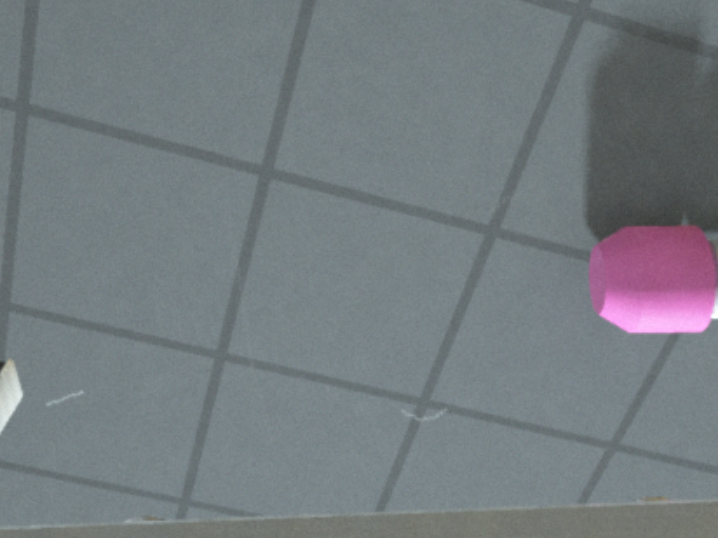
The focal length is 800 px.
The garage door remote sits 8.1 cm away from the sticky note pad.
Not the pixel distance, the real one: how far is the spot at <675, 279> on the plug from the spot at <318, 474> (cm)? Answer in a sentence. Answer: Going straight from the spot at <675, 279> on the plug to the spot at <318, 474> covers 11.7 cm.
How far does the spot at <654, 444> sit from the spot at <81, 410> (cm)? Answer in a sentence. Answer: A string stretched from the spot at <81, 410> to the spot at <654, 444> would measure 15.7 cm.
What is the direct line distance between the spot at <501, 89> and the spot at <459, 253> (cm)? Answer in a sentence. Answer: Taking depth into account, the spot at <501, 89> and the spot at <459, 253> are 4.2 cm apart.
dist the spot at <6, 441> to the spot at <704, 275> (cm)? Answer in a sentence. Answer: The 3D distance between the spot at <6, 441> and the spot at <704, 275> comes to 18.8 cm.
